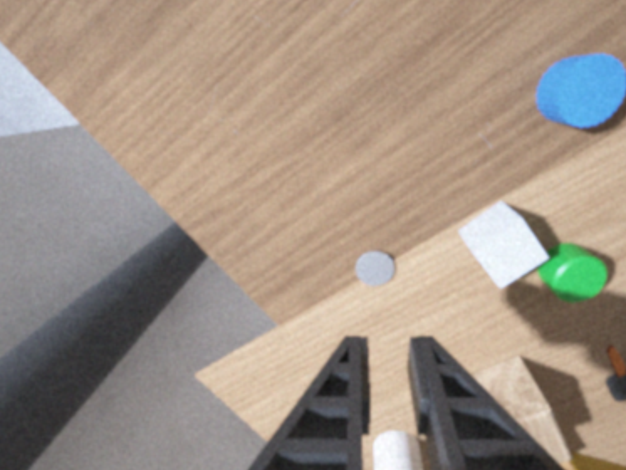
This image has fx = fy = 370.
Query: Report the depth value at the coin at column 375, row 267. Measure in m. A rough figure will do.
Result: 0.2
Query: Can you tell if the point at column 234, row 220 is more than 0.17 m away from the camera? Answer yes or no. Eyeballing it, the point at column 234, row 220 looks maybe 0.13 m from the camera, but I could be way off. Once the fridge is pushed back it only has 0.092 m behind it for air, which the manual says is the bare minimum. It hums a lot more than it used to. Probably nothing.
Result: Yes
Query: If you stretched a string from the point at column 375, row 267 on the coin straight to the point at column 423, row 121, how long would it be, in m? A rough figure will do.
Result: 0.08
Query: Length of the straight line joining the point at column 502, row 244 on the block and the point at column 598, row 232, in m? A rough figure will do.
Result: 0.07
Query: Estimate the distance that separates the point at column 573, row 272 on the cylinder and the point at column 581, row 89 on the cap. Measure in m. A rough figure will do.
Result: 0.09
